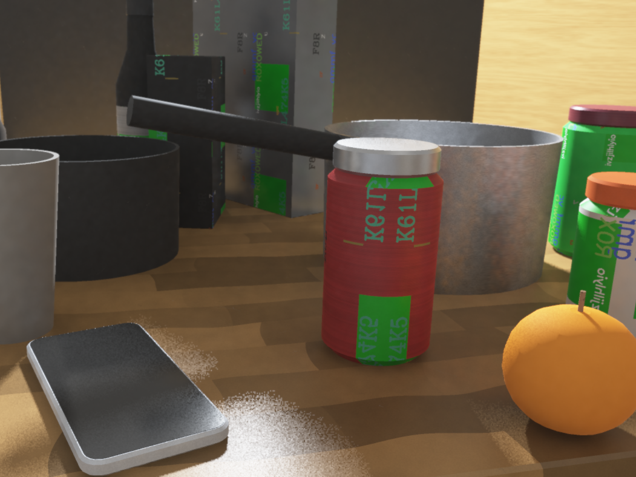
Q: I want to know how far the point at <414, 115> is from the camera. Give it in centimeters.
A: It's about 147 centimeters away.
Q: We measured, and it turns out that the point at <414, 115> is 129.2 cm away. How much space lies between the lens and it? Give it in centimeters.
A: According to the information above, 129.2 centimeters.
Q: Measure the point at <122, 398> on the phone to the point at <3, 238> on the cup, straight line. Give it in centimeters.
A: Straight line: 11.2 centimeters.
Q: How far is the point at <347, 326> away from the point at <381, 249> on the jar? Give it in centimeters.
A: 4.6 centimeters
